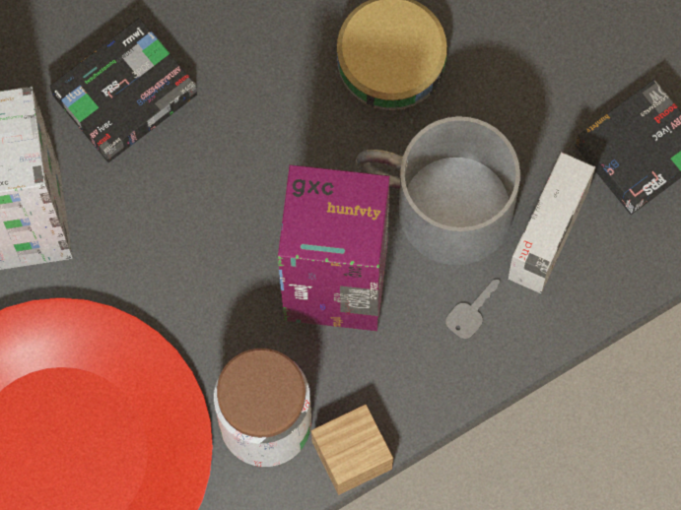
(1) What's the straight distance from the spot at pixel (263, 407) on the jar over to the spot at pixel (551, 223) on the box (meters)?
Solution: 0.26 metres
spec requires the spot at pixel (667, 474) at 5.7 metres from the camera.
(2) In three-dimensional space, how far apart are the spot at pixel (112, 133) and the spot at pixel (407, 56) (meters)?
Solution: 0.23 metres
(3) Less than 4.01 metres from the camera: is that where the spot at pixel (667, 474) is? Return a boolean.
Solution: true
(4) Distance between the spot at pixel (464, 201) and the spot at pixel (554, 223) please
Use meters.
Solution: 0.1 metres
